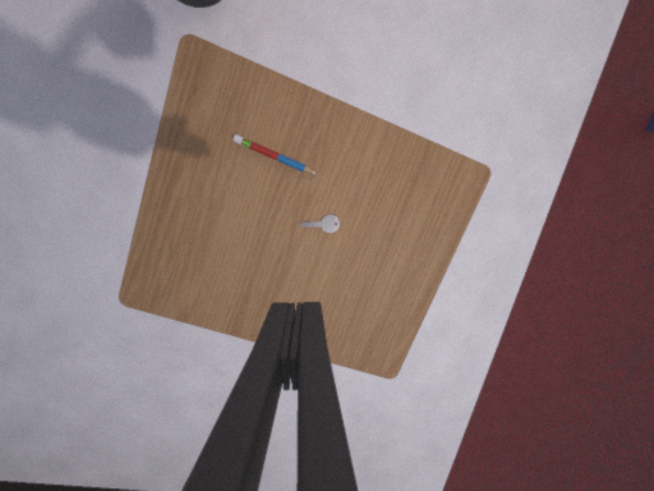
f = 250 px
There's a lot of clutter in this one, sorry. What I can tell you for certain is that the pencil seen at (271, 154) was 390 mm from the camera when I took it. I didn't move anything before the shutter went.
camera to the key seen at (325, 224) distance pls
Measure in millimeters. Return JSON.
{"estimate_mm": 427}
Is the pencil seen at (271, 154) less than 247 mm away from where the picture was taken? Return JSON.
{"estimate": false}
